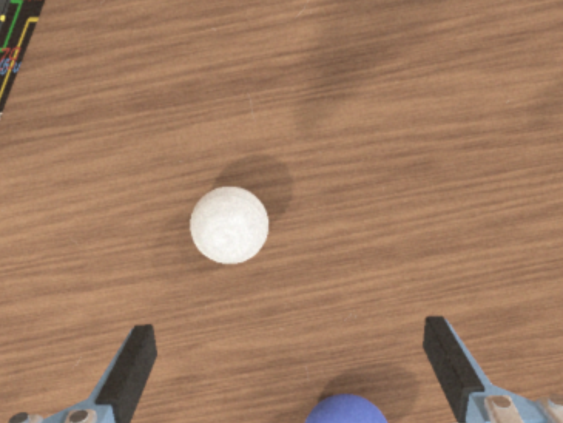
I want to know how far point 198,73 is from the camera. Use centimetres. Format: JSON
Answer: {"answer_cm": 24.1}
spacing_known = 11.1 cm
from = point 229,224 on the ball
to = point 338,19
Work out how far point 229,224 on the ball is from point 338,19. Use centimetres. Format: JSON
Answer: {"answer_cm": 11.1}
